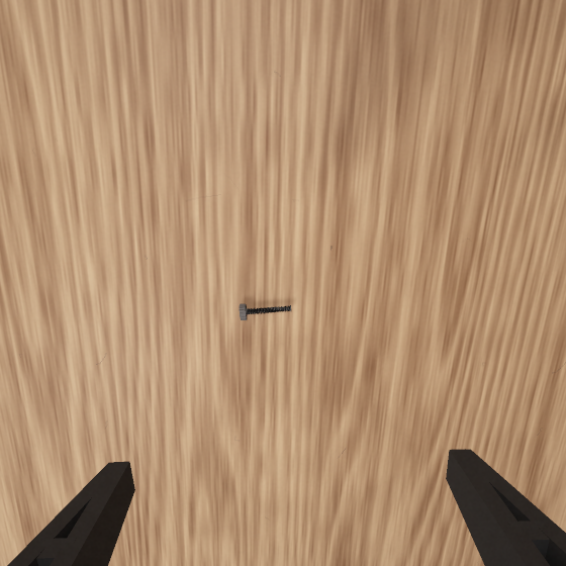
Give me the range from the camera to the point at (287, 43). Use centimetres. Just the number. 14.8
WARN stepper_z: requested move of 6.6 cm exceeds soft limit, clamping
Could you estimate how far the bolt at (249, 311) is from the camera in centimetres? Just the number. 17.4
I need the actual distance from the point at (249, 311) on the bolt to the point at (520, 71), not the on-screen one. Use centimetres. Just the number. 14
